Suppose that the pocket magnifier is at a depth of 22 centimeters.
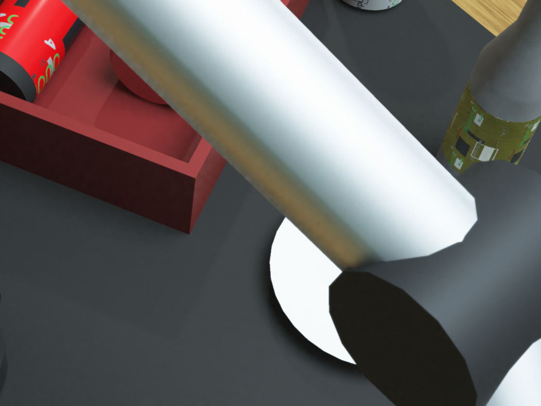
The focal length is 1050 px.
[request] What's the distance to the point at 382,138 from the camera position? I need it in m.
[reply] Somewhere near 0.333 m.
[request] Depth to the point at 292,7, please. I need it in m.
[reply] 0.874 m or so.
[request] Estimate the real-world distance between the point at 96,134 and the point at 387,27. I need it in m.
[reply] About 0.322 m apart.
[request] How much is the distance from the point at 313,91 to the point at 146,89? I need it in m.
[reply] Around 0.538 m, point to point.
